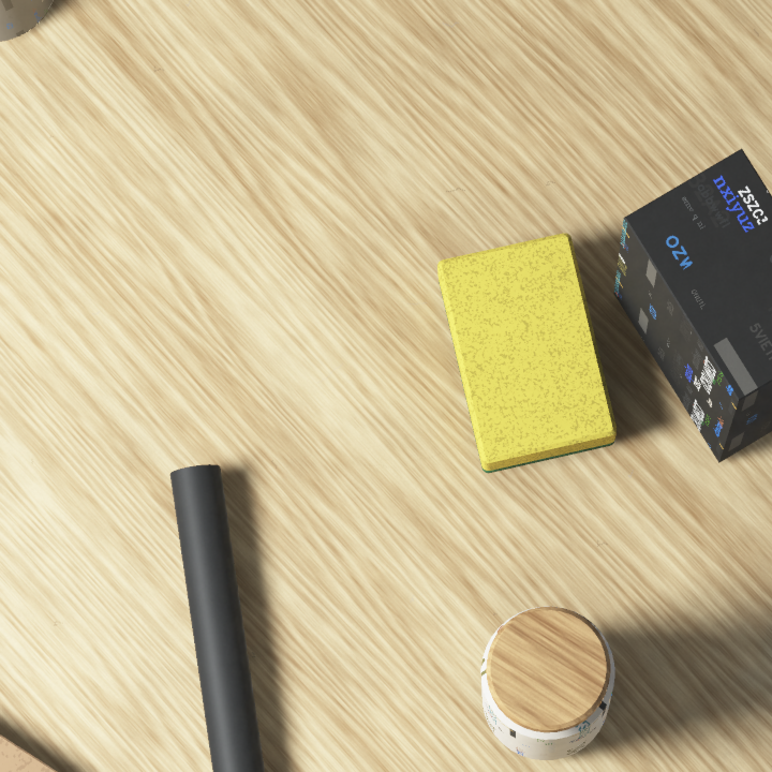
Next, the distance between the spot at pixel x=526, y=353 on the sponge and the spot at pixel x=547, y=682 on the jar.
0.2 m
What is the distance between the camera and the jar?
1.84 m
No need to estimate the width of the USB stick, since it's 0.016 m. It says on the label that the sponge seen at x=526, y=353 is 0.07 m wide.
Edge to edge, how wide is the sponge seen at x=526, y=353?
0.07 m
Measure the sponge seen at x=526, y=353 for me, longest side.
0.11 m
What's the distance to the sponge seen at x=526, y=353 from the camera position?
2.01 m
